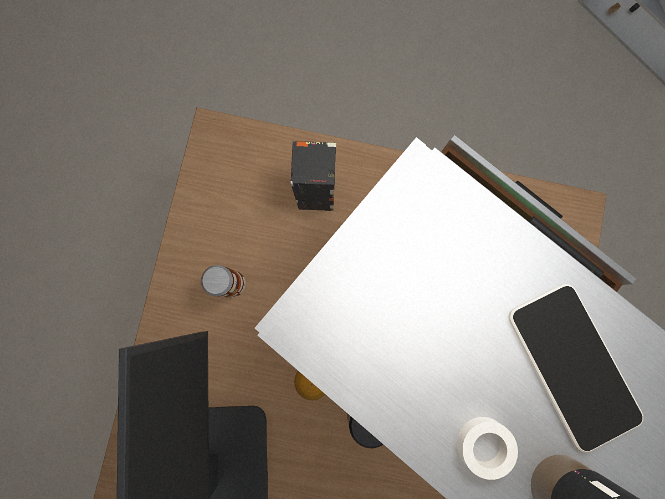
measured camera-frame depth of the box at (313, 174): 72.5 cm
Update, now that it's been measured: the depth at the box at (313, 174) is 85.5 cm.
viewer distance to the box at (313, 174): 85.5 cm
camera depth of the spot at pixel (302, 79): 228.4 cm
